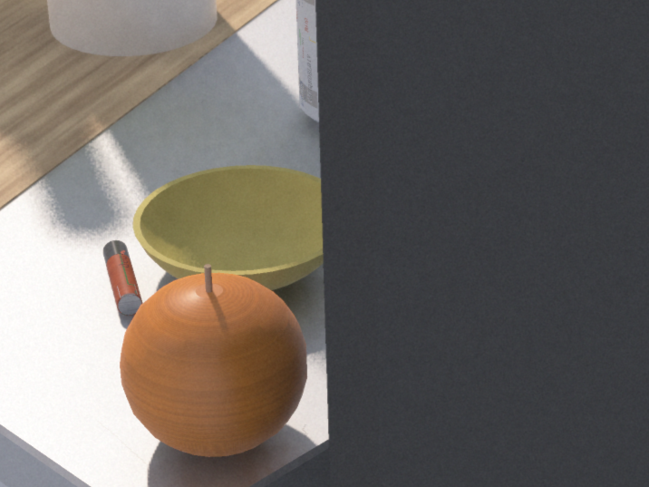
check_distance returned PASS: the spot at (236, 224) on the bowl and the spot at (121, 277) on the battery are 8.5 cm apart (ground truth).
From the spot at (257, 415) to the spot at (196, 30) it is 47.3 cm.
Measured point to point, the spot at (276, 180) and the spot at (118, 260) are 10.3 cm apart.
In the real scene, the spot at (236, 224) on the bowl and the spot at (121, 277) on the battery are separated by 8.5 cm, point to point.
